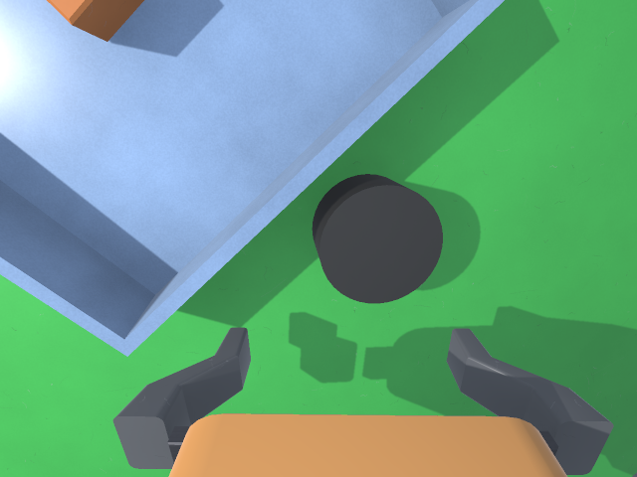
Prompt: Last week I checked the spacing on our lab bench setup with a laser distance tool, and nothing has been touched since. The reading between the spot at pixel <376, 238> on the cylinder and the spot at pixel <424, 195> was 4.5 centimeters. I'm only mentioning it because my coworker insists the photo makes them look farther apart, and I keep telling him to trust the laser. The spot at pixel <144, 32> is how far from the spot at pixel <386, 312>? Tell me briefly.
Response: 16.9 centimeters

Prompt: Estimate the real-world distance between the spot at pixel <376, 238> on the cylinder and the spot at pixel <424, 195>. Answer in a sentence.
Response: I get 4.5 centimeters.

